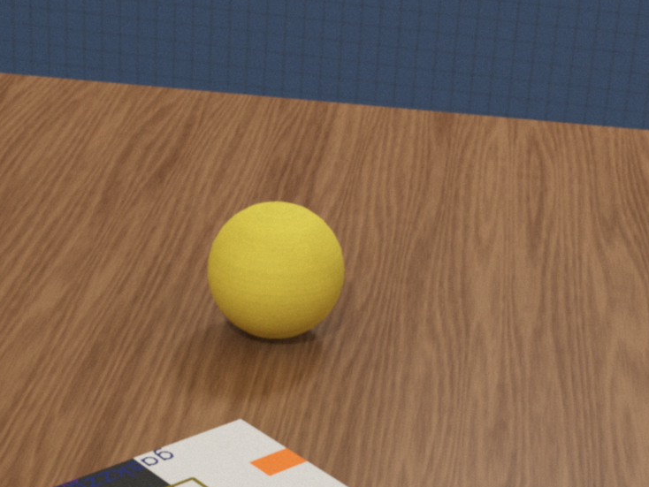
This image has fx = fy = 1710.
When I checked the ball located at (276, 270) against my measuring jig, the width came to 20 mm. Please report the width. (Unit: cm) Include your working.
Actual span ≈ 2.0 cm (from the question)
So the width is 2.0 cm.
